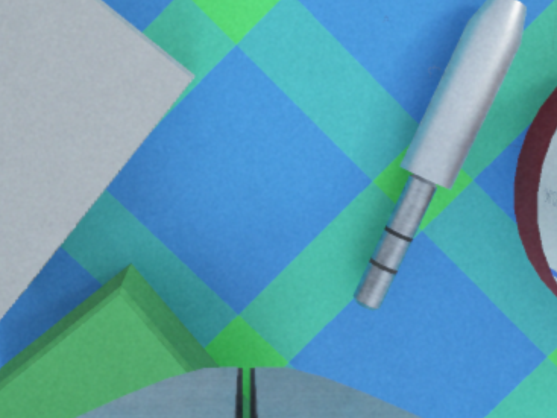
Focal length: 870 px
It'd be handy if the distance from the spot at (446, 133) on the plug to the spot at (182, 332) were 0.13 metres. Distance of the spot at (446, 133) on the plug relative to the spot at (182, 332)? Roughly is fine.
0.07 metres.
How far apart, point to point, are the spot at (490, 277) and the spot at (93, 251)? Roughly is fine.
0.09 metres.
